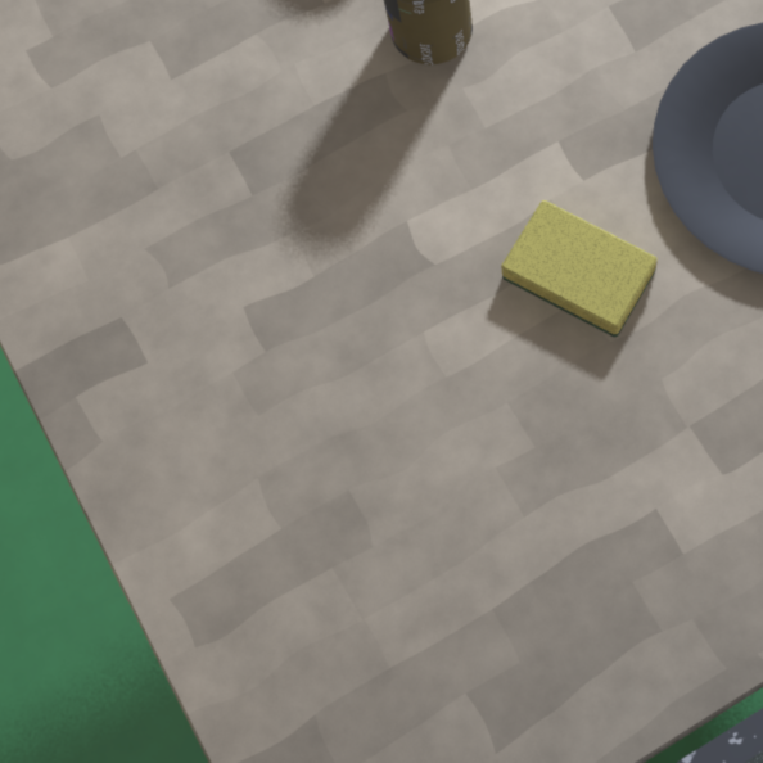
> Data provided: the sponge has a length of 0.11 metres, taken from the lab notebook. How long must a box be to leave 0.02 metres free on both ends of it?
That would be 0.15 metres.
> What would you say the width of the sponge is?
0.07 metres
